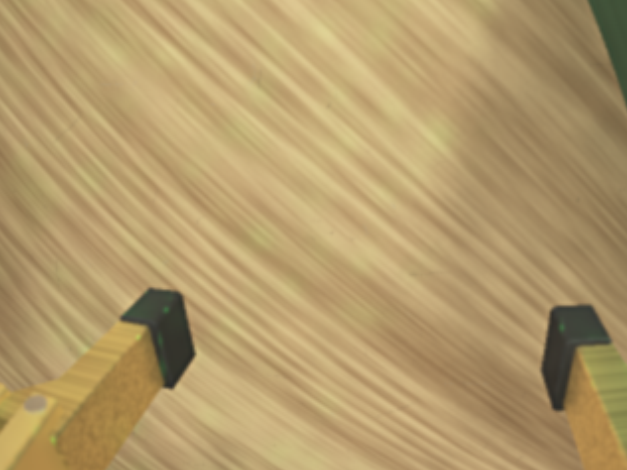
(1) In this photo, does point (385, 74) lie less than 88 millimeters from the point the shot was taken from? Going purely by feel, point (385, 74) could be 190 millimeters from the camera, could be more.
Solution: No.
